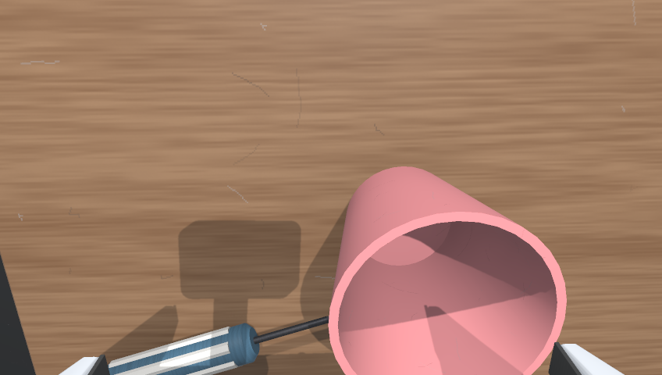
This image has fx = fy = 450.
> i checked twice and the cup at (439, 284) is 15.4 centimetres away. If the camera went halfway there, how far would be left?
7.7 centimetres
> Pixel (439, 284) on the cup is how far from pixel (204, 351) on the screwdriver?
Approx. 8.9 centimetres
